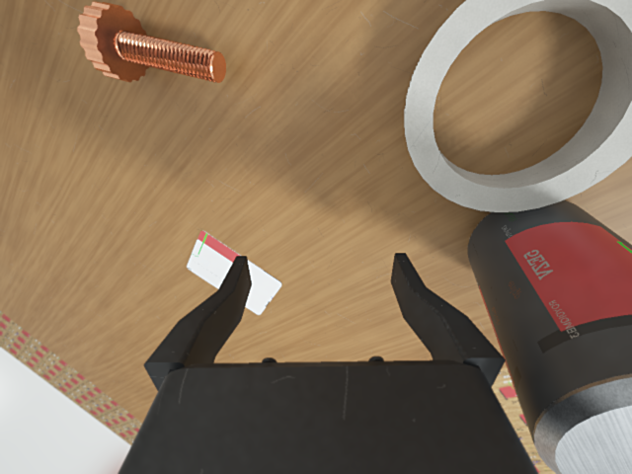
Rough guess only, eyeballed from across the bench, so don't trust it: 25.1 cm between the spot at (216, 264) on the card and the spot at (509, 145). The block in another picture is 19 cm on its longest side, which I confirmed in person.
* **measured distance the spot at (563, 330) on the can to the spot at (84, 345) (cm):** 56
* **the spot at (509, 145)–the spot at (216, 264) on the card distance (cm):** 23.8
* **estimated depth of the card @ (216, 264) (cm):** 25.9
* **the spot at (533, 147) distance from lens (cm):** 15.1
